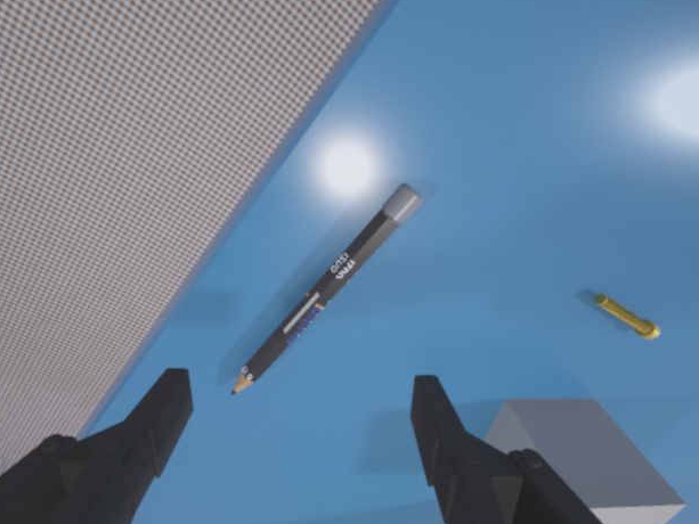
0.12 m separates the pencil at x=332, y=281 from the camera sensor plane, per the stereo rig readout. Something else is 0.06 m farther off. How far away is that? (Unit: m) 0.18 m
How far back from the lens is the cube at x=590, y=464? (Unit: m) 0.157 m
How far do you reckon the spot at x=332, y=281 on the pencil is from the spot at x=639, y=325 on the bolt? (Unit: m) 0.128 m
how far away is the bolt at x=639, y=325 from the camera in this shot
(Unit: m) 0.155 m
